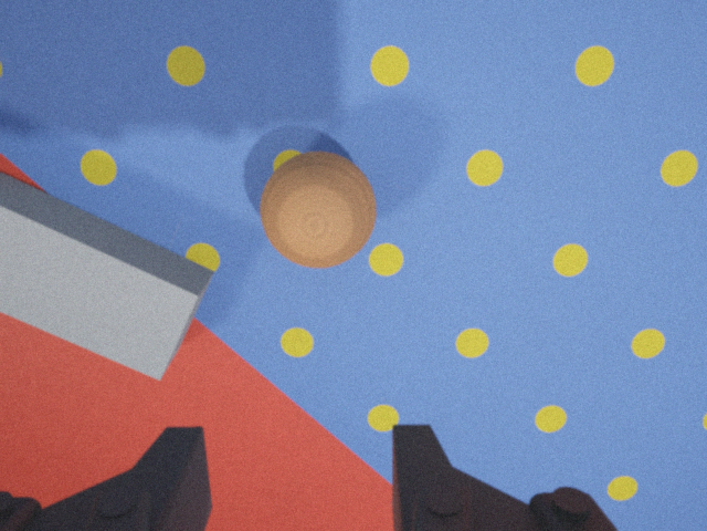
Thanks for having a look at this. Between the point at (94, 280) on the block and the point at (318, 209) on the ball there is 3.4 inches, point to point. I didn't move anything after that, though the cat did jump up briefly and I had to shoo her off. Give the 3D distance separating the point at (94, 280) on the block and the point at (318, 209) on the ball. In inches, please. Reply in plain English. I get 3.4 inches.
